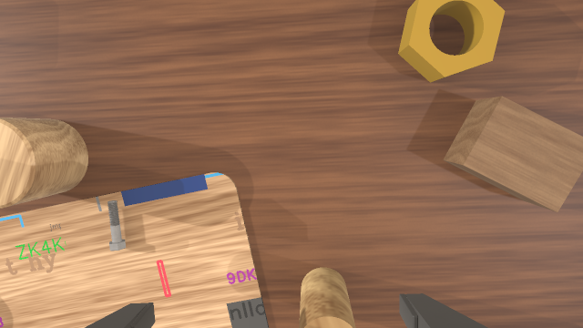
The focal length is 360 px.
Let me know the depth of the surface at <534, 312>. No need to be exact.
about 8 inches

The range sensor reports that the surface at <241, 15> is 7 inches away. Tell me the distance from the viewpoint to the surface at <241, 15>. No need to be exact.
7 inches

